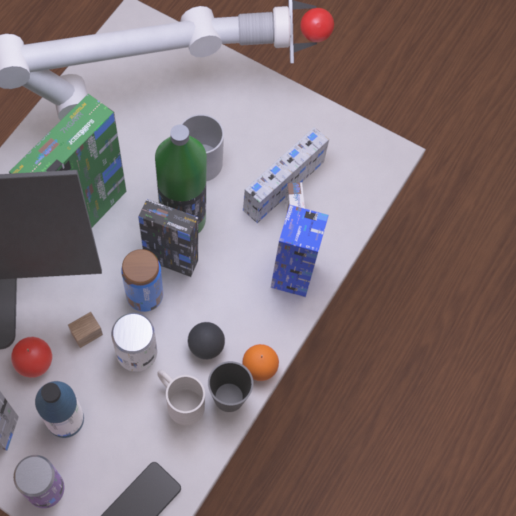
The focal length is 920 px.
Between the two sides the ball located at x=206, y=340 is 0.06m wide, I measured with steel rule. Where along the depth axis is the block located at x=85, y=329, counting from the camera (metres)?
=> 1.52m
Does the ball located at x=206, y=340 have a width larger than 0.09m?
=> No
